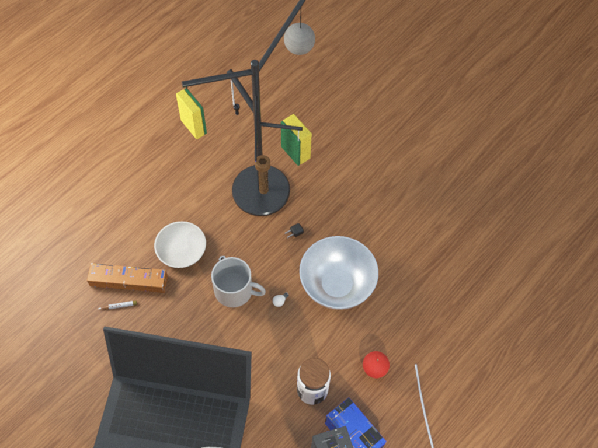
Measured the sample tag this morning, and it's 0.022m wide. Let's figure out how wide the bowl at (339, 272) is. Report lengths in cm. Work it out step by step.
Depth ≈ 190.6 cm
Endpoints: (311, 245), (365, 299)
Apparent size = √((365 − 311)² + (299 − 245)²) = 76 px
Focal length ≈ 810 px
Physical size = depth × apparent size ÷ focal length = 190.6 × 76 ÷ 810 = 17.9 cm
